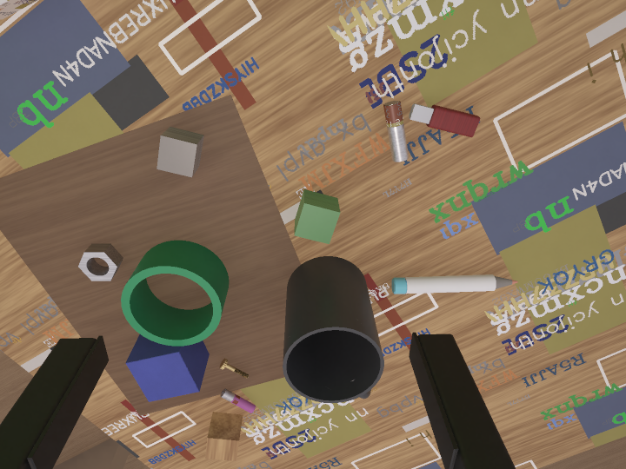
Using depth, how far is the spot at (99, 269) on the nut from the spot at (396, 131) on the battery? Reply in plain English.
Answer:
The spot at (99, 269) on the nut and the spot at (396, 131) on the battery are 31.2 centimeters apart.
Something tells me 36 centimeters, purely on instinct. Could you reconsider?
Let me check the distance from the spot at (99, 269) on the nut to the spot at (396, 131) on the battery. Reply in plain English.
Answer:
Measured point to point, the spot at (99, 269) on the nut and the spot at (396, 131) on the battery are 31.2 centimeters apart.
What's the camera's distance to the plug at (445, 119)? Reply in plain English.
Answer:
The camera sees the plug at (445, 119) at a depth of 37.2 centimeters.
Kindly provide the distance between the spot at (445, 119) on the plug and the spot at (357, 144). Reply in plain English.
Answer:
Going straight from the spot at (445, 119) on the plug to the spot at (357, 144) covers 7.6 centimeters.
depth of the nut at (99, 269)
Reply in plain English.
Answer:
The camera sees the nut at (99, 269) at a depth of 43.7 centimeters.
